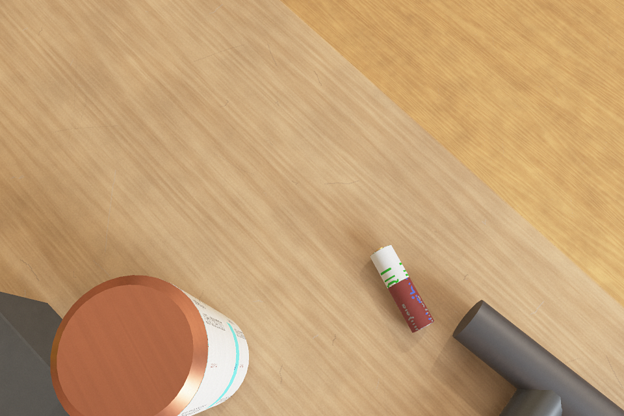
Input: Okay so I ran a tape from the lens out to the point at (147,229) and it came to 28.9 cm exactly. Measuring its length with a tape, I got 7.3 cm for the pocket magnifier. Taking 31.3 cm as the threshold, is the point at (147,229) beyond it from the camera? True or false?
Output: false
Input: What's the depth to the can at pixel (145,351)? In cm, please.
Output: 15.6
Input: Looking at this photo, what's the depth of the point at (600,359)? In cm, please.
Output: 27
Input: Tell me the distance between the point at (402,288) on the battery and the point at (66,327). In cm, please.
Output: 16.1
